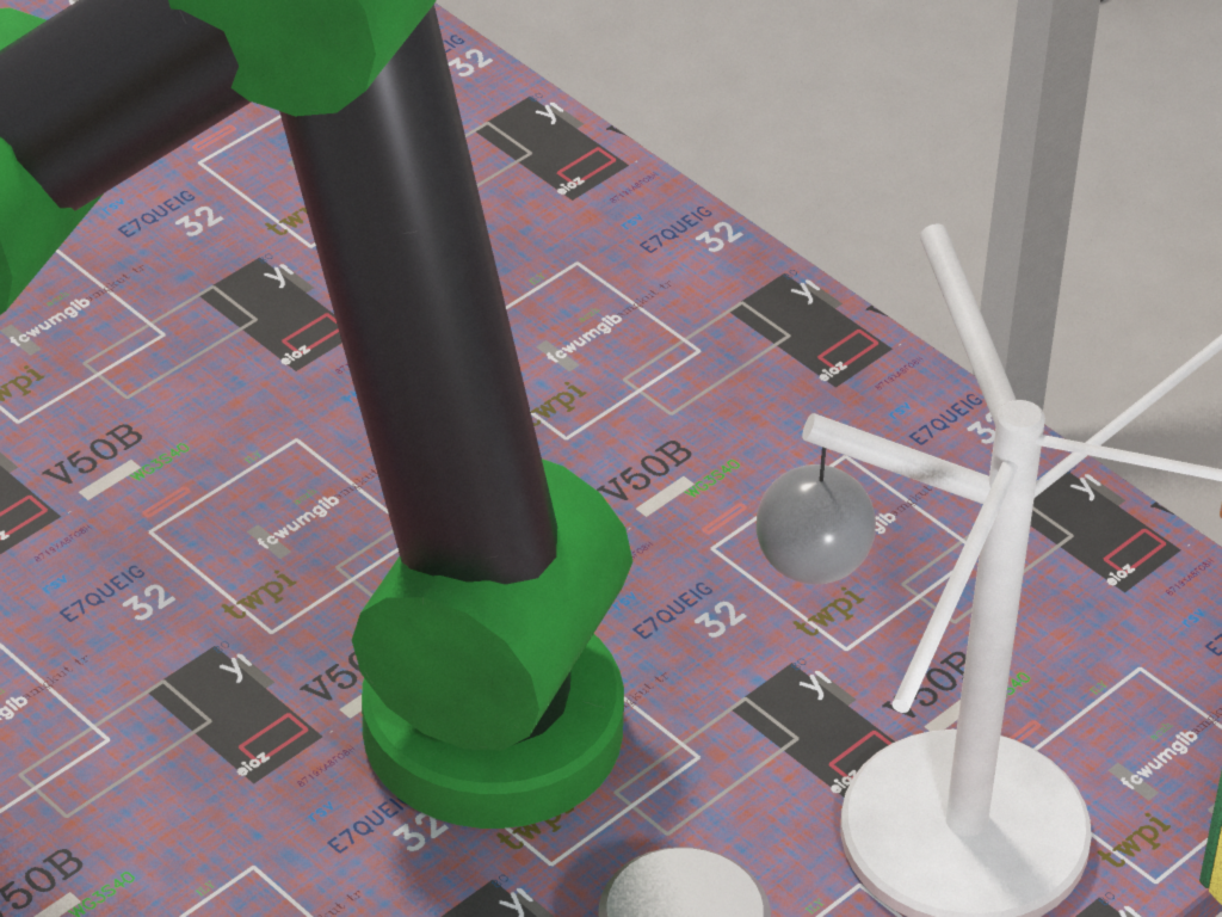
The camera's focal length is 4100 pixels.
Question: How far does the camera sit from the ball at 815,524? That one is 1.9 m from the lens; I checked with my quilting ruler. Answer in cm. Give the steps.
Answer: Depth ≈ 190.0 cm (from the question)
Answer: 190.0 cm
